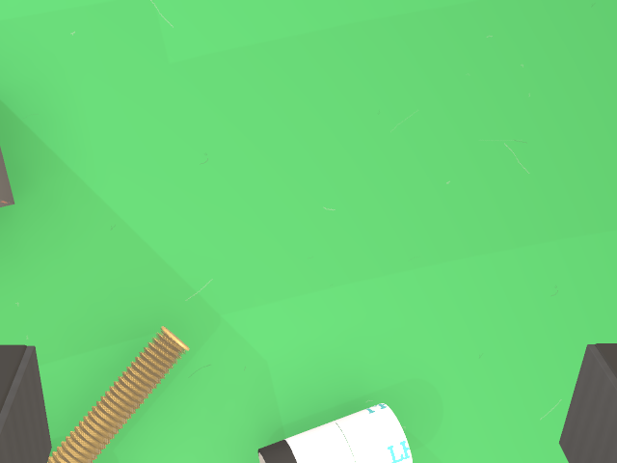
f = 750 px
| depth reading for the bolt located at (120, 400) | 306 mm. |
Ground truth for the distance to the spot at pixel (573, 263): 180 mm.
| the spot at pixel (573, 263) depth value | 180 mm. |
